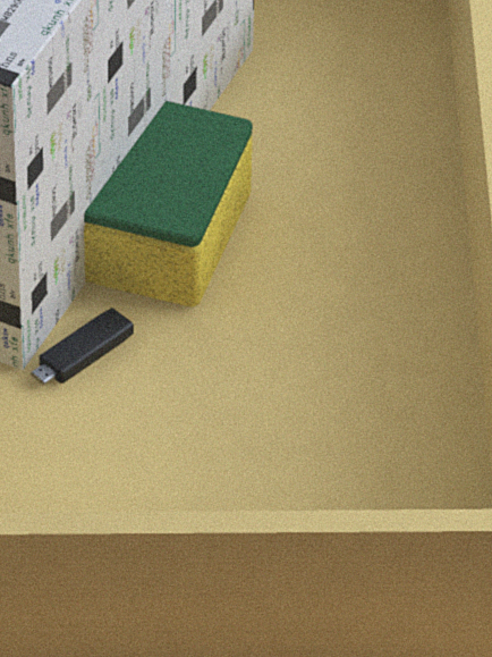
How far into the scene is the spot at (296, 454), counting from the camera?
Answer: 147 cm, roughly.
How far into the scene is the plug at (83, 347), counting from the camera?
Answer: 150 cm from the camera.
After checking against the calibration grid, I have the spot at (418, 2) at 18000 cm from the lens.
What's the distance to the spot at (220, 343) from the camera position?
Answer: I'd estimate 151 cm.
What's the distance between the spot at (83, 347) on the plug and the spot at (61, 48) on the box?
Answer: Looks like 13 cm.
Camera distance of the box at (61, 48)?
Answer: Roughly 142 cm from the viewpoint.
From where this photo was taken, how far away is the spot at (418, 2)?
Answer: That 18000 cm doesn't fit this picture. I'd estimate 165 cm.
